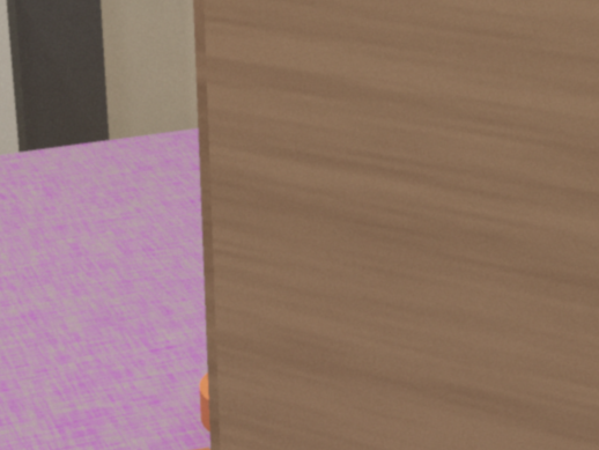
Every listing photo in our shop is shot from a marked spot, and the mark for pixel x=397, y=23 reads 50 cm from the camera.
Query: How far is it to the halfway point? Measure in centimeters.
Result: 25 centimeters
